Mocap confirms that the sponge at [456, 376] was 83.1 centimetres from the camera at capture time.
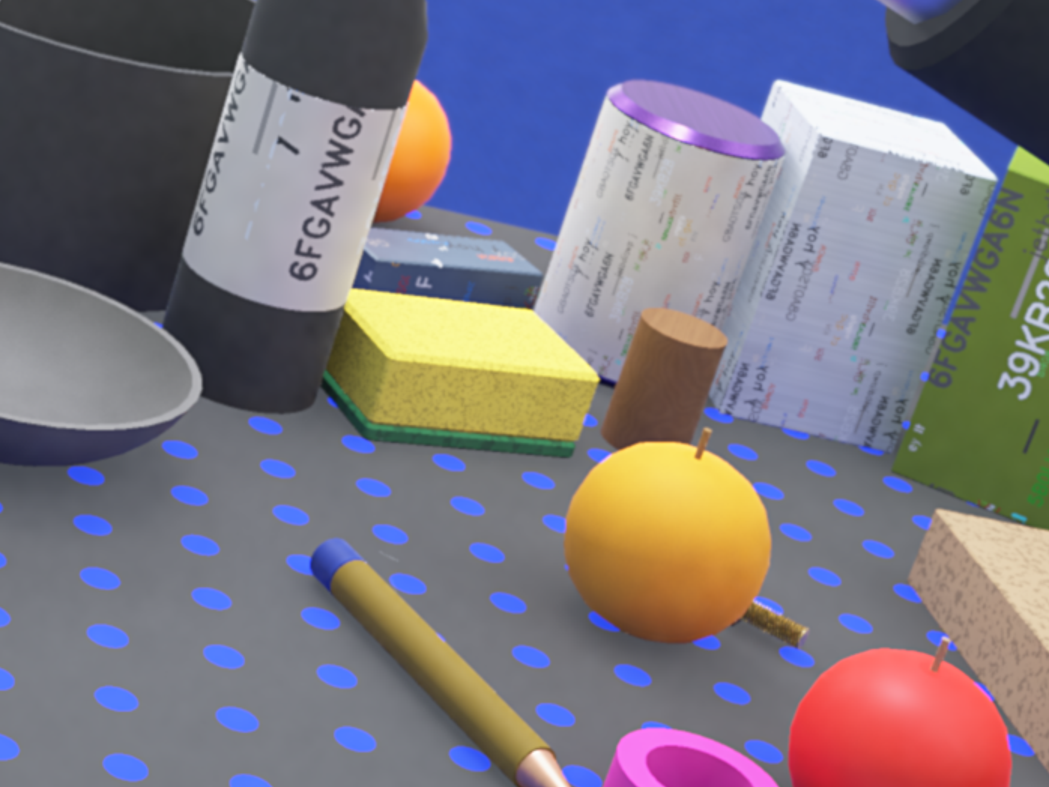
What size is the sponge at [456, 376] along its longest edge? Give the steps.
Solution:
Depth ≈ 83.1 cm (from the question)
Opposite edges: (328, 361), (592, 392)
Size in pixels = √((592 − 328)² + (392 − 361)²) = 266 px
Focal length ≈ 2660 px
Real size = depth × size in pixels ÷ focal length = 83.1 × 266 ÷ 2660 = 8.3 cm
